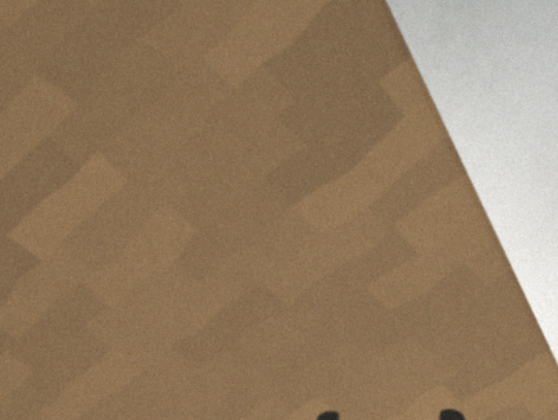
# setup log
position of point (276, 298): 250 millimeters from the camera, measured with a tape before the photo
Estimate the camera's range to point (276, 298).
250 millimeters
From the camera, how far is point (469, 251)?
236 millimeters
